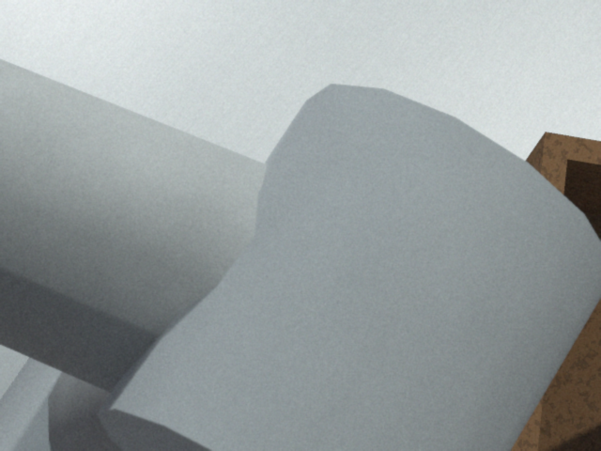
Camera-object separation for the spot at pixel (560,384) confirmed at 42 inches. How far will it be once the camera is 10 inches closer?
32 inches.
